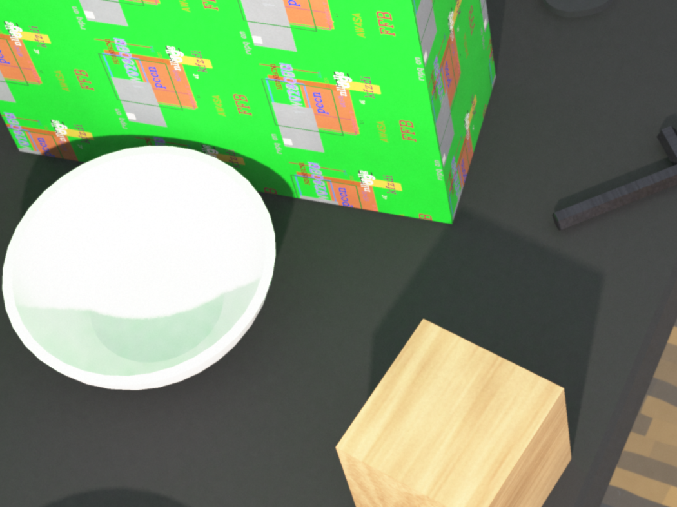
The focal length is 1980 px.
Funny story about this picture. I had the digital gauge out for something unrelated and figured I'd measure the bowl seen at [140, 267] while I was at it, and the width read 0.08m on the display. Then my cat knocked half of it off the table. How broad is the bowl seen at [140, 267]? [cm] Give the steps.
Physical size: about 8.0 cm, as given
There's nothing to calculate: the width is 8.0 cm.
